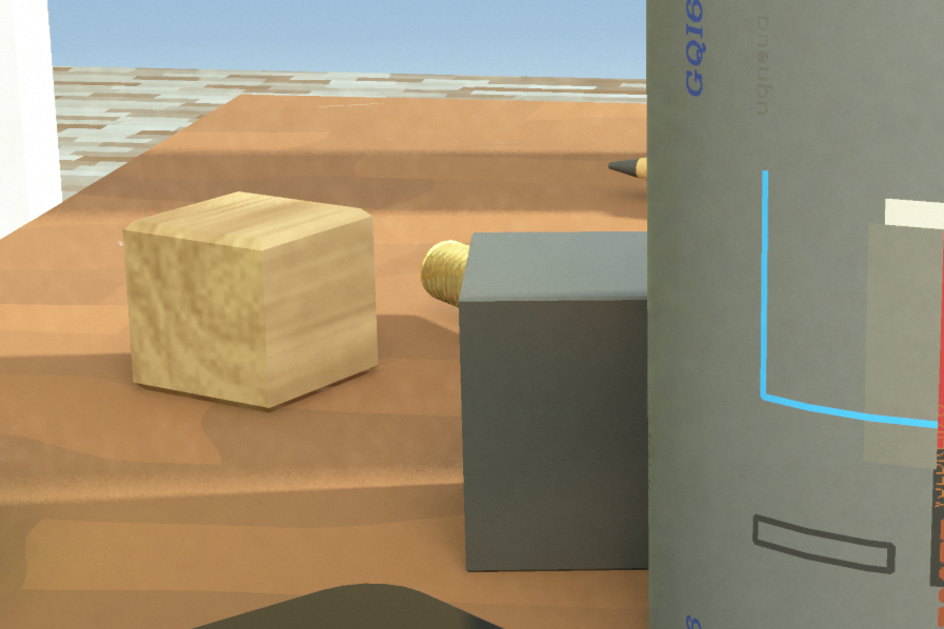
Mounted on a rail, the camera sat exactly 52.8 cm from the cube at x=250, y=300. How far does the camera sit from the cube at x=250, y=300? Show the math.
Depth = 52.8 cm (given)
Answer: 52.8 cm
